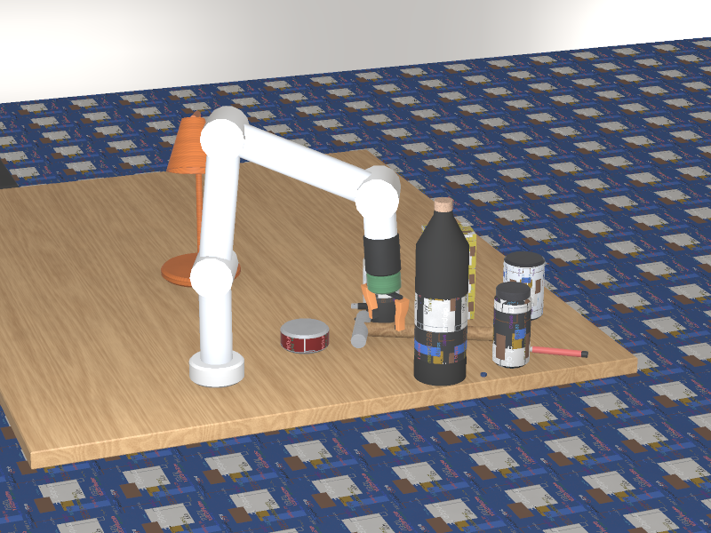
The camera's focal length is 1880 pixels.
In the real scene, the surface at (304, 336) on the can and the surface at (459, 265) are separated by 0.3 m, point to point.
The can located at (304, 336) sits 3.2 m from the camera.
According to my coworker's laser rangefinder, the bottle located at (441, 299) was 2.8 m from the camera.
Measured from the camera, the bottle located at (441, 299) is 2.8 m away.
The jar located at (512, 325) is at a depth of 2.9 m.
